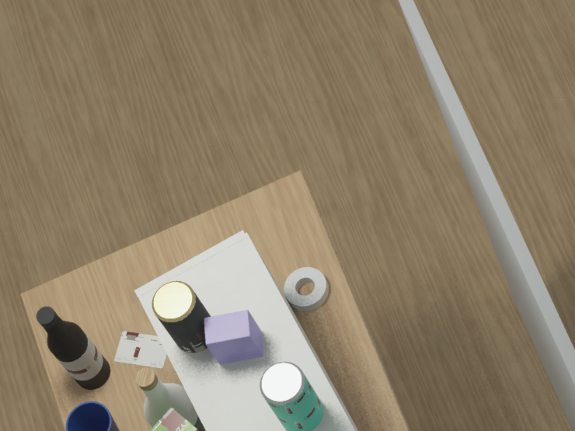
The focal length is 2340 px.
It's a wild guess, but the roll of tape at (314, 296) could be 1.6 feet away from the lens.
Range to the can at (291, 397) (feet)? 10.7 feet
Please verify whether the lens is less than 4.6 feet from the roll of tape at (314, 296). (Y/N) N
